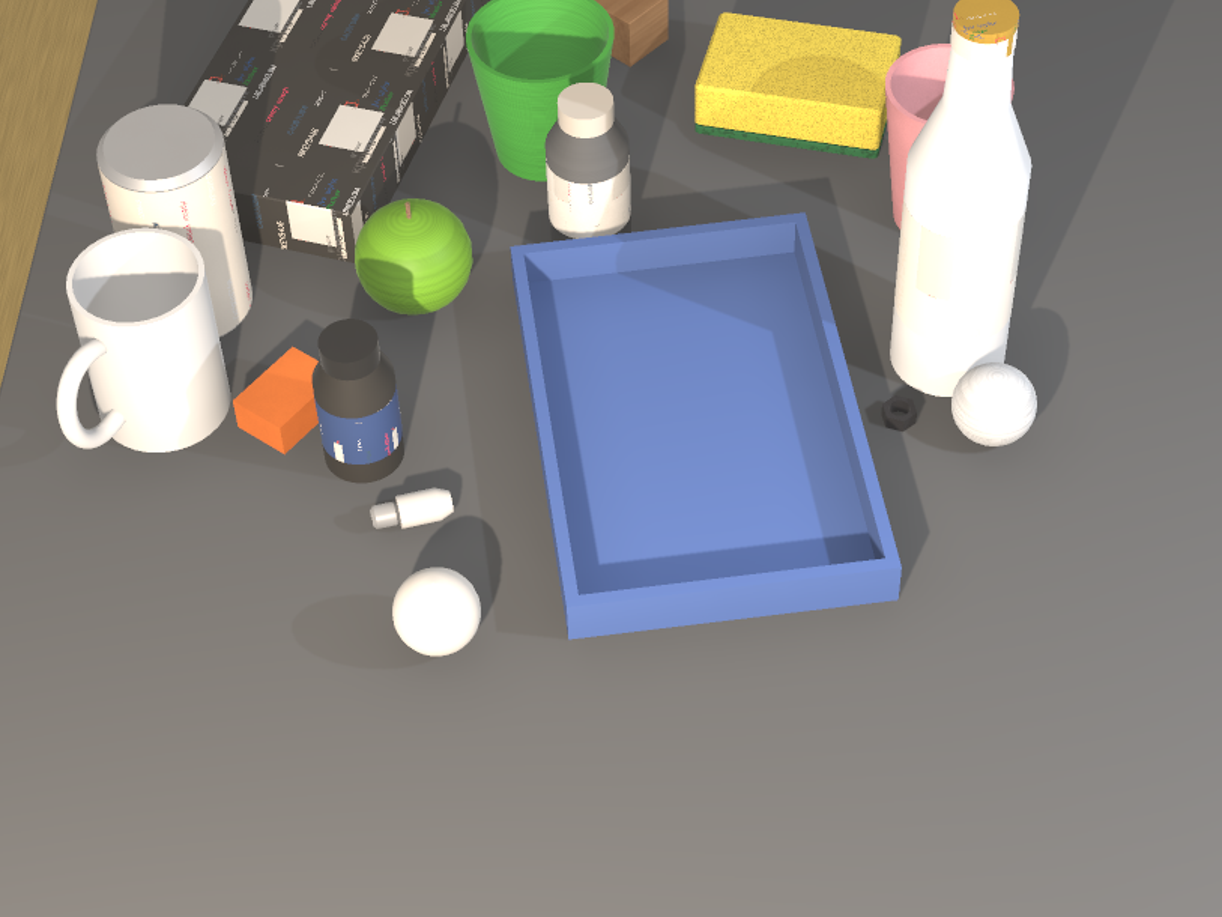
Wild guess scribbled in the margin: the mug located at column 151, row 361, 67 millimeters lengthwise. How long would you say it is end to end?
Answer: roughly 115 millimeters
